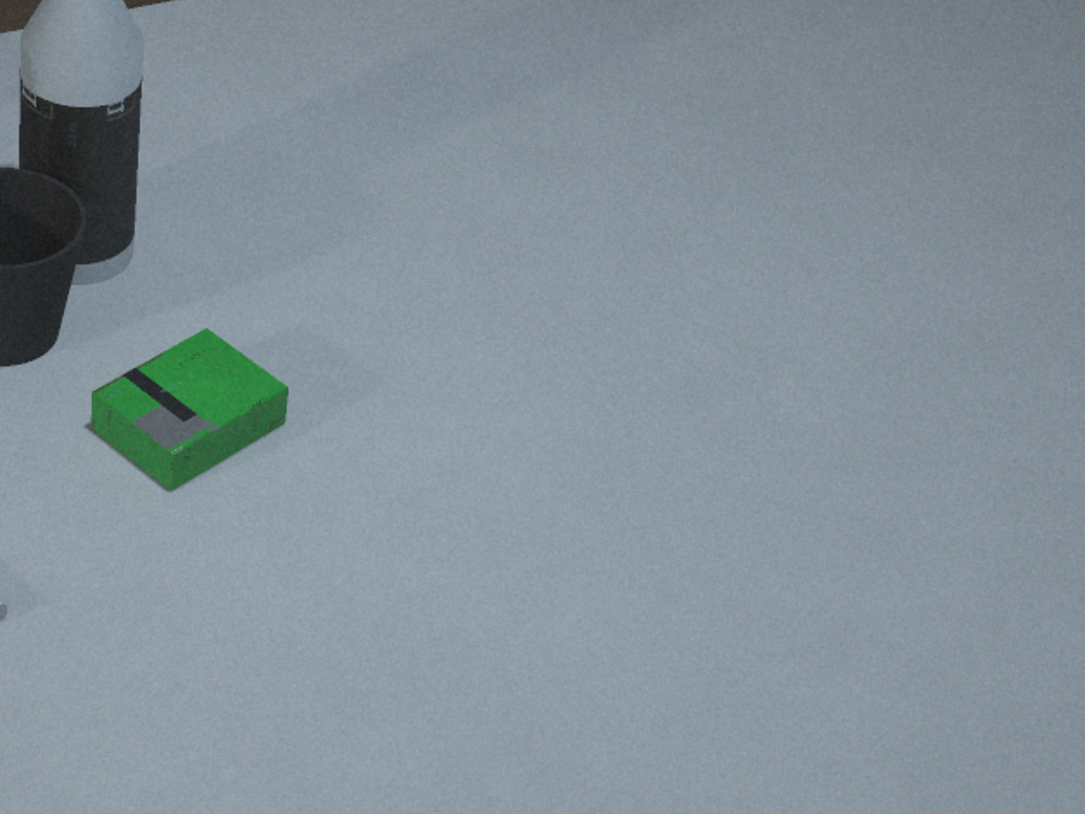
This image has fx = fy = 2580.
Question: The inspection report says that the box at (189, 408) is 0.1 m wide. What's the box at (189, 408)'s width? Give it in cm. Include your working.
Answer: Real size = 10.0 cm (as stated)
Answer: 10.0 cm
